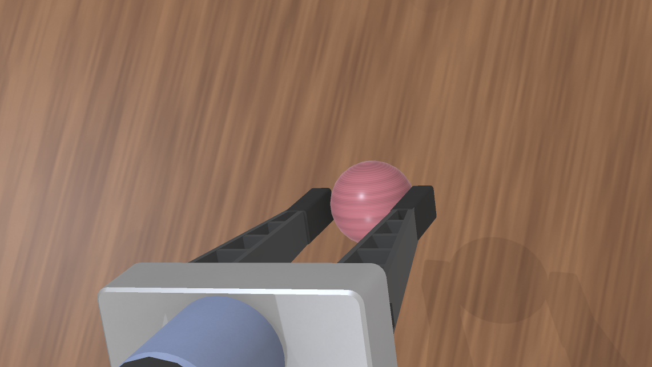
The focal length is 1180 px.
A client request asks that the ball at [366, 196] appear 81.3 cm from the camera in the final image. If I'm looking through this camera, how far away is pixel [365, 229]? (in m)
0.508 meters
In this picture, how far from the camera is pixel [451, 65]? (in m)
0.652 meters
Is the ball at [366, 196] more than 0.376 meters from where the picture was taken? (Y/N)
Y
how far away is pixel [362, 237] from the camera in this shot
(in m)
0.512 meters
